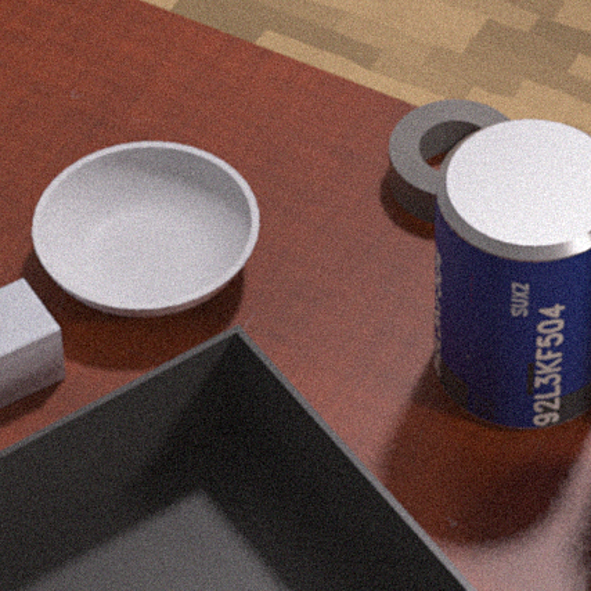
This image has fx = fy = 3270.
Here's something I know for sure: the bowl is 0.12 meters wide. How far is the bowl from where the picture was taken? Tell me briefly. 1.79 meters.
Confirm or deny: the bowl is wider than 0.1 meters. Yes
